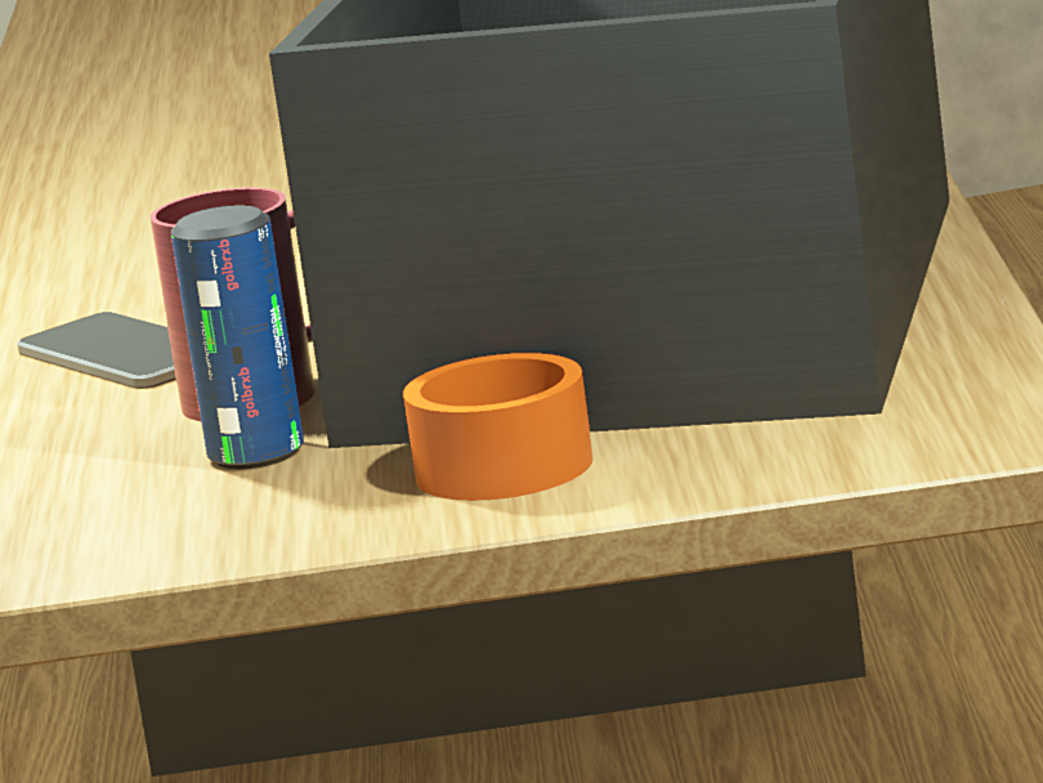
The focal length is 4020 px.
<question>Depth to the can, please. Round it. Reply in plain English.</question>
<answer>The can sits 213 cm from the camera.</answer>
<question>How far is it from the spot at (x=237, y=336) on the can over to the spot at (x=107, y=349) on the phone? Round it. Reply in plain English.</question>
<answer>The distance from the spot at (x=237, y=336) on the can to the spot at (x=107, y=349) on the phone is 27 cm.</answer>
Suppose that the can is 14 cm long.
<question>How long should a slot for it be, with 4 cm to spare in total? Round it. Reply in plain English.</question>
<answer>It works out to 18 cm.</answer>
